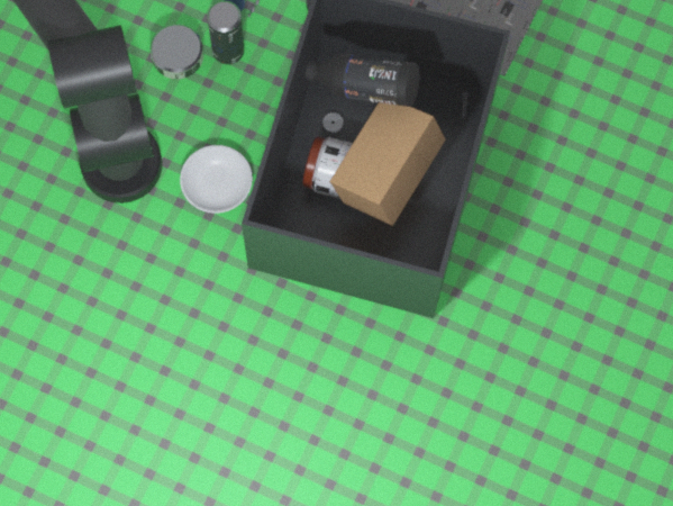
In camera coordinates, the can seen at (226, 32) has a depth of 8.7 feet.
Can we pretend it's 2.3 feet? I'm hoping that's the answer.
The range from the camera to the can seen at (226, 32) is 8.7 feet.
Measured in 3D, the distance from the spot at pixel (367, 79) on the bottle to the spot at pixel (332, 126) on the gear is 0.7 feet.
